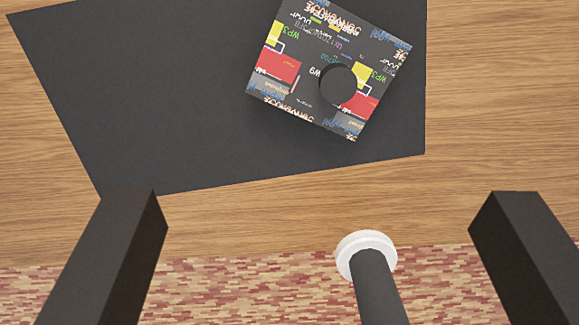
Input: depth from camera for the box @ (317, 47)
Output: 32.7 centimetres
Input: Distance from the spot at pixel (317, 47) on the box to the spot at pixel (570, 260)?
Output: 28.4 centimetres
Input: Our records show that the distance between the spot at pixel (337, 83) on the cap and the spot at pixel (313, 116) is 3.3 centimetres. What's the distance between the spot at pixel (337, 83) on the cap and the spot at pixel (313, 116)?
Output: 3.3 centimetres
